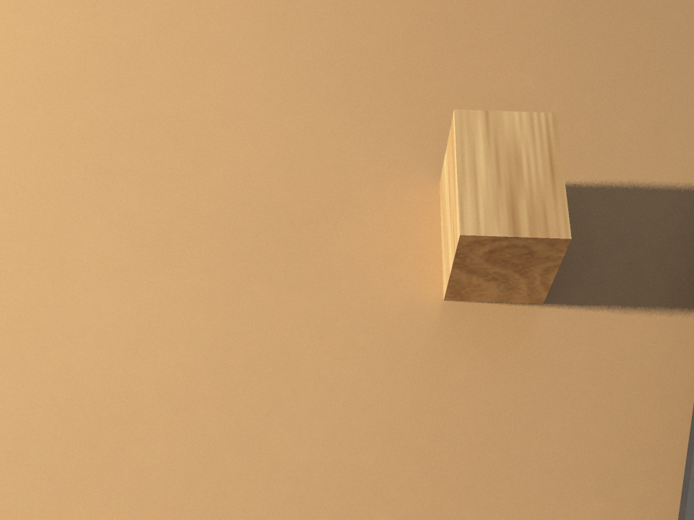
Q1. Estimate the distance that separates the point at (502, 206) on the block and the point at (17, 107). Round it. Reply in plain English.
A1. They're about 17 centimetres apart.

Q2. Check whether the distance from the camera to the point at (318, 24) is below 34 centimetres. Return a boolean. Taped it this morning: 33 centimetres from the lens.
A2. True

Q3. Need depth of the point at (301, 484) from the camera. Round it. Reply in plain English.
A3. 25 centimetres.

